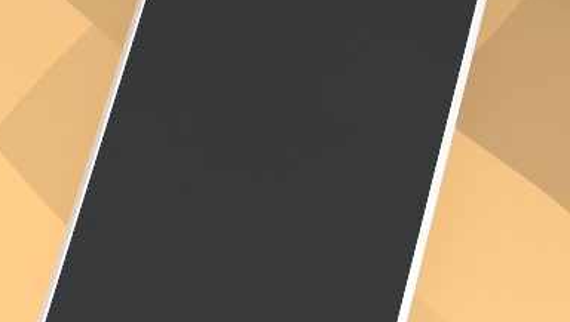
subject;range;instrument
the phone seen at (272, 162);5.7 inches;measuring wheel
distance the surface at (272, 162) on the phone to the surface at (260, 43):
0.9 inches.
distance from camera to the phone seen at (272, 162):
5.7 inches.
